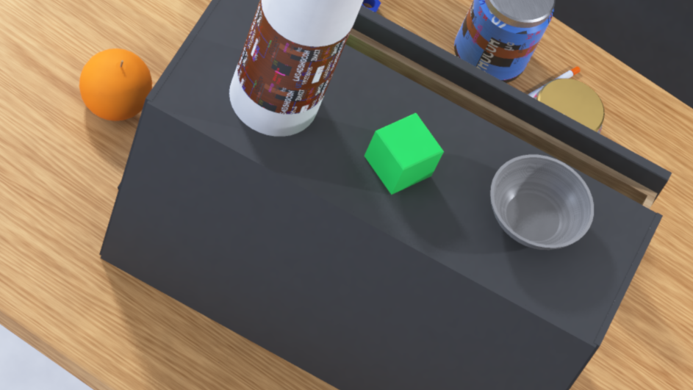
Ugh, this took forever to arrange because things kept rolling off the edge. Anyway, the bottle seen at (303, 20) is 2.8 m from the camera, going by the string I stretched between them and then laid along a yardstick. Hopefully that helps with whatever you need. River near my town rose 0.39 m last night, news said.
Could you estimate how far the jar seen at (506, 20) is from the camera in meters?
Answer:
It's 3.51 m away.
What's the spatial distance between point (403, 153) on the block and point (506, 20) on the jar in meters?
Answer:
Straight line: 0.6 m.
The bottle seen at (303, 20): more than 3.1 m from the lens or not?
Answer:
No
